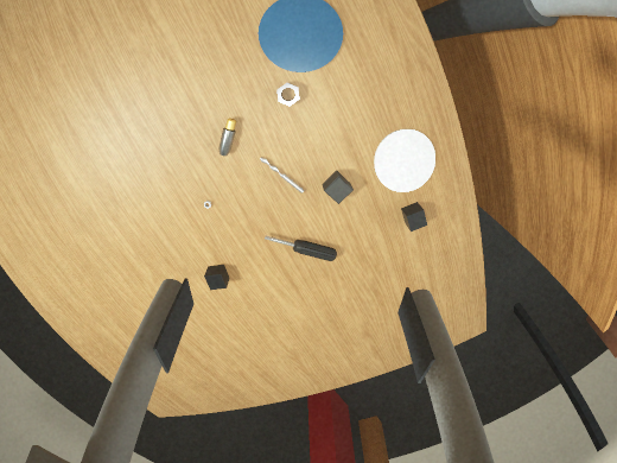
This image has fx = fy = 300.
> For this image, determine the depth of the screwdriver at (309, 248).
About 16.8 in.
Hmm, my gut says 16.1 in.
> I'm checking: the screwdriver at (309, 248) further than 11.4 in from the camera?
Yep.
